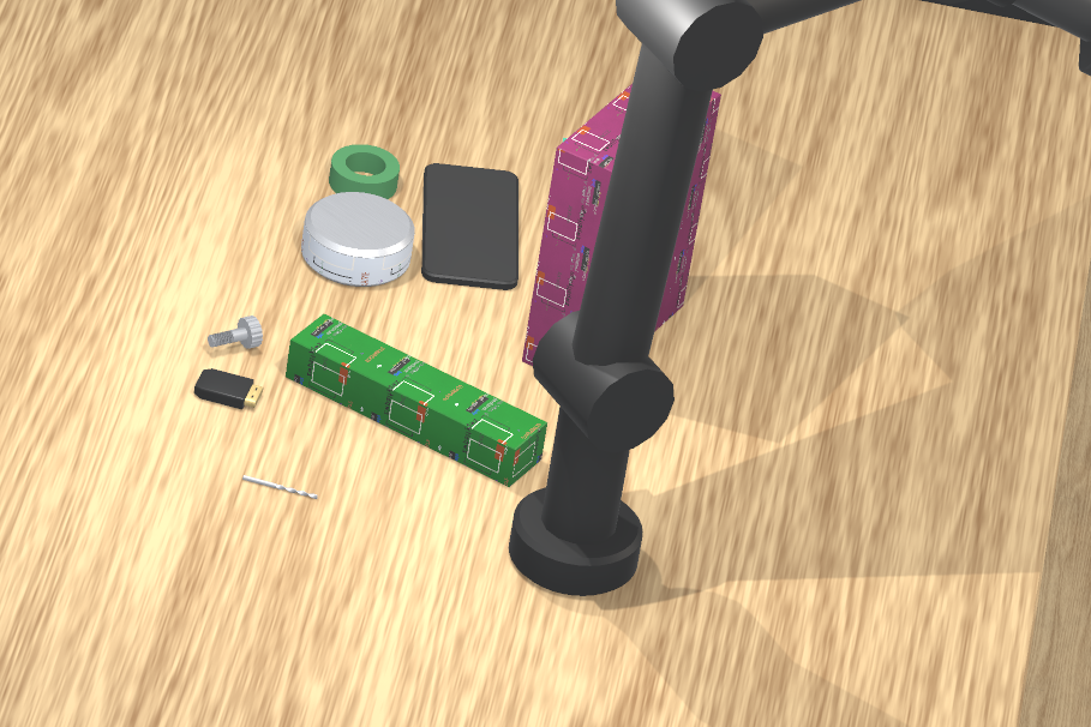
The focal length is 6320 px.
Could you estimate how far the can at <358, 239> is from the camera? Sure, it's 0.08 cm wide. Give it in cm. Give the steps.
0.08 cm can't be right, so I'll go by the picture.
True size ≈ 8.5 cm
Edge pixels: (303, 231), (412, 247)
Apparent size = sqrt((412 - 303)^2 + (247 - 231)^2) = 110 px
Distance from the camera = focal length * true size / apparent size = 6320 * 8.5 / 110 = 488.4 cm
